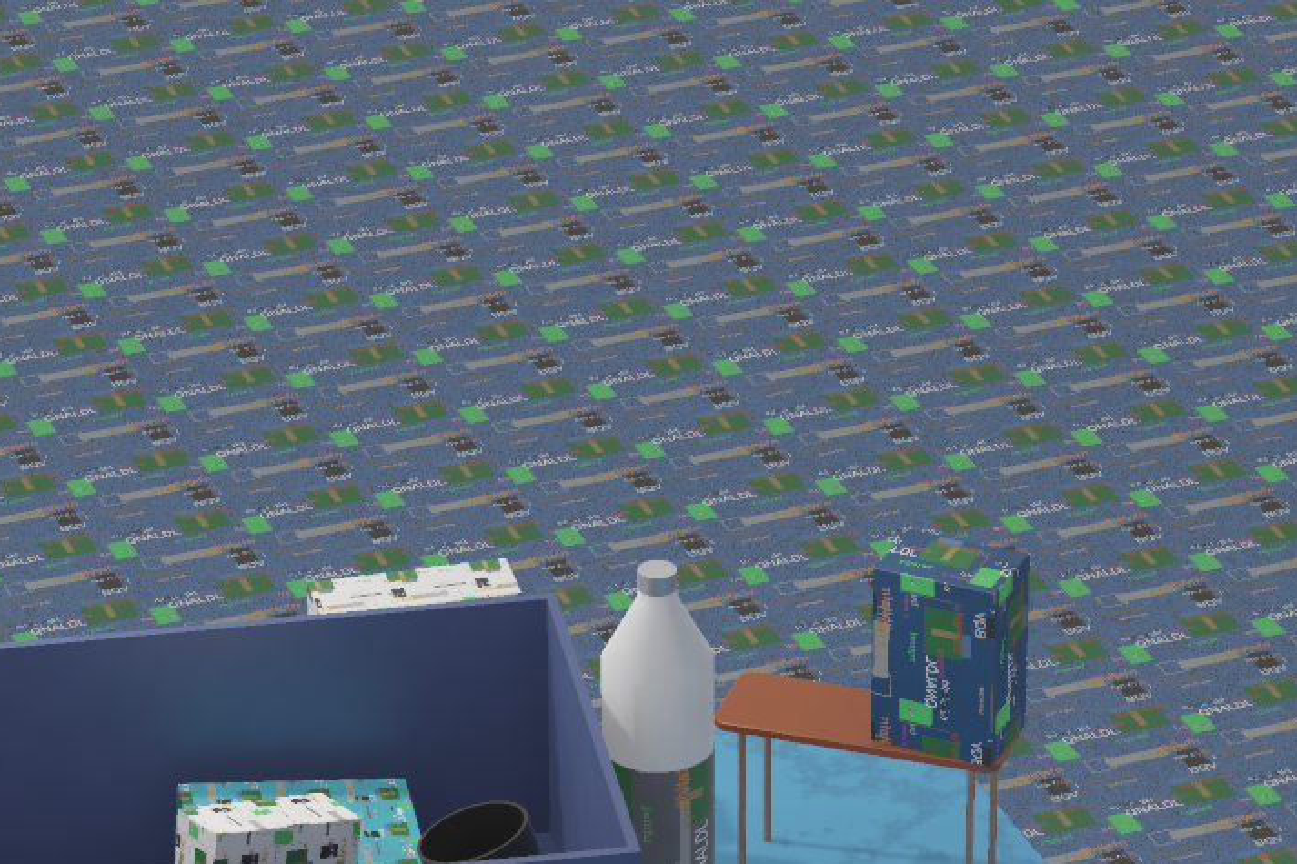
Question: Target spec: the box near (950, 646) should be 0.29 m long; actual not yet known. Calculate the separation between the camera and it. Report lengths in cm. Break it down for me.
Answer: Actual span: about 17.0 cm
Edge pixels: (946, 756), (952, 540)
Span in the image = sqrt((952 - 946)^2 + (756 - 540)^2) = 216 px
Focal length: about 6640 px
Depth = focal length * actual span / span in the image = 6640 * 17.0 / 216 = 522.6 cm
